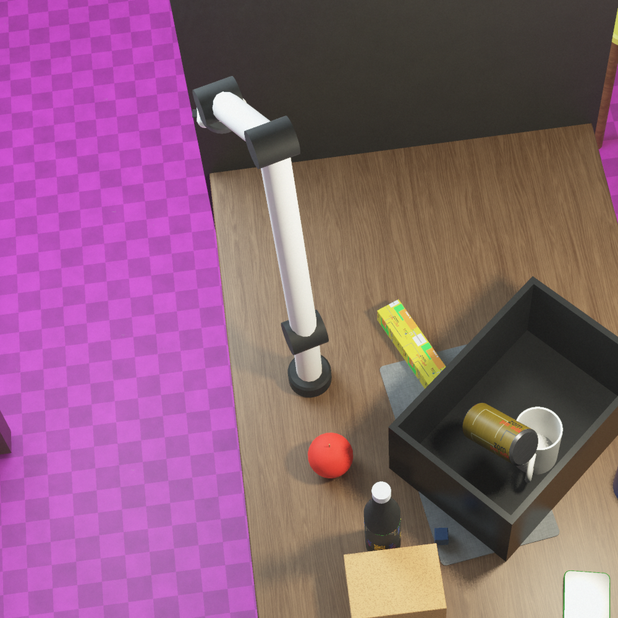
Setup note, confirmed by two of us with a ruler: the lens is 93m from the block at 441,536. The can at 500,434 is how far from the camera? ~2.57m.
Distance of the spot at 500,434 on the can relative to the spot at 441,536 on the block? ~0.21m.
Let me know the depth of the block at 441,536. I think there's been a mix-up: it looks like 2.63m, not 93m.
